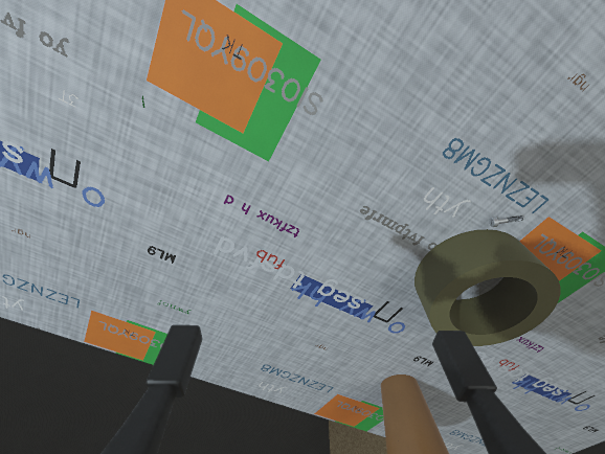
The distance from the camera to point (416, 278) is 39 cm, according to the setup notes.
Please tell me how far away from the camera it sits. 39 cm
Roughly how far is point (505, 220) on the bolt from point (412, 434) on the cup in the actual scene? 33.1 cm
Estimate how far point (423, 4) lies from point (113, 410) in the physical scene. 313.4 cm
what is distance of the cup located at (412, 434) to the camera 42.4 cm
